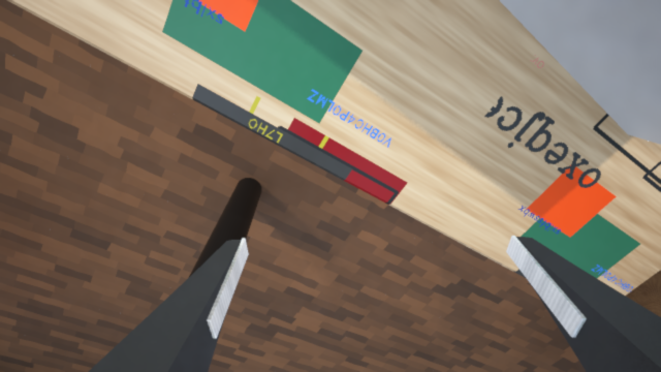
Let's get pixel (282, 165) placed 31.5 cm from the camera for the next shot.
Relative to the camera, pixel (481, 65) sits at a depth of 15.7 cm.
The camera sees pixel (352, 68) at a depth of 15.4 cm.
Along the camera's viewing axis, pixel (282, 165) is 102.3 cm out.
